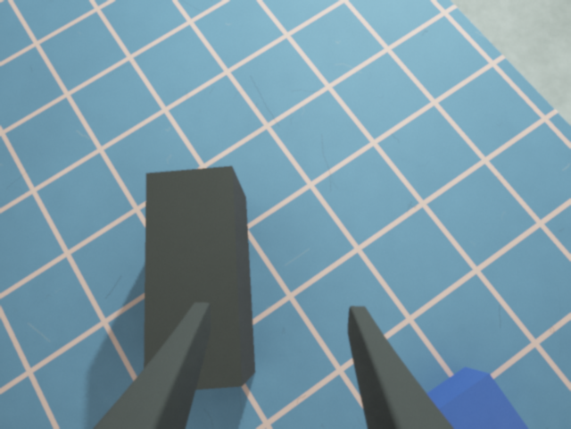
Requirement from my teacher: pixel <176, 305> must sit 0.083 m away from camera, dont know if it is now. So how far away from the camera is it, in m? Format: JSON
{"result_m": 0.187}

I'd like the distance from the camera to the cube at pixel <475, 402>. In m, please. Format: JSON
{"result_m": 0.193}

